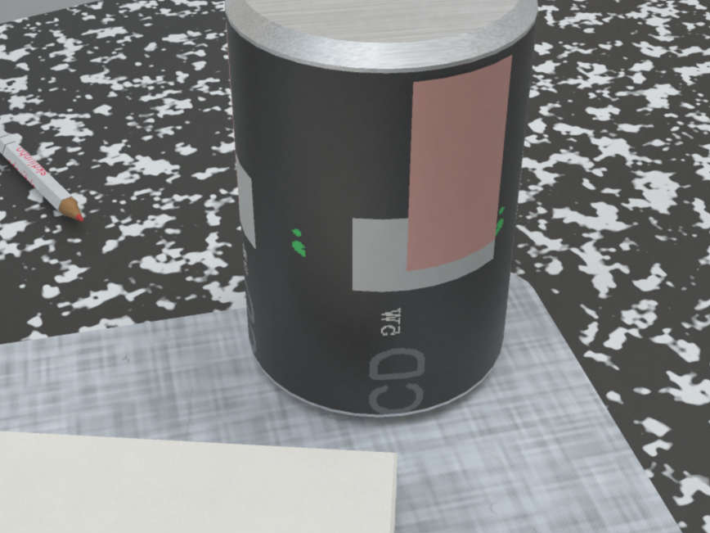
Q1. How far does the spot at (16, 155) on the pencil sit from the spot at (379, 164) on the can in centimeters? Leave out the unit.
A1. 19.9

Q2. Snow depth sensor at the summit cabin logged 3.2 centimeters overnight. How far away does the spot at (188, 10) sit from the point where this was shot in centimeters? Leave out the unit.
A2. 51.6

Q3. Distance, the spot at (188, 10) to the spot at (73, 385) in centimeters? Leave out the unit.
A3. 25.8

